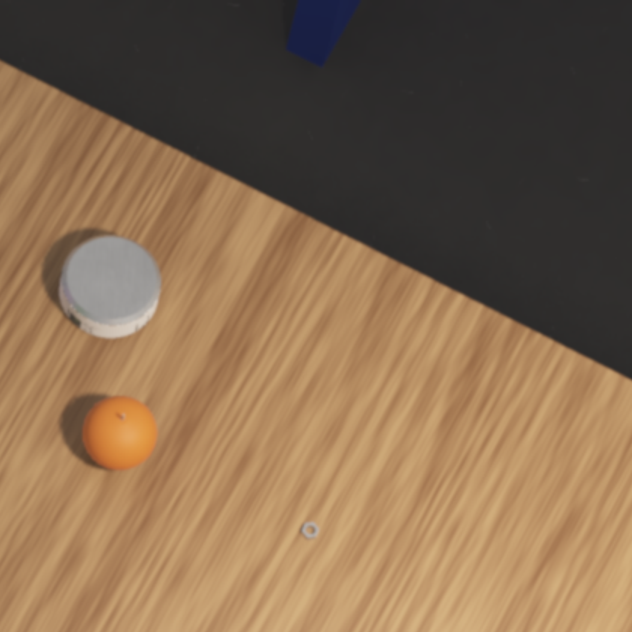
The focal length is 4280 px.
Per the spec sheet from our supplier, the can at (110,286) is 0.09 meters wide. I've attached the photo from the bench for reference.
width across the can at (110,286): 0.09 meters
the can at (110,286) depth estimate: 3.87 meters
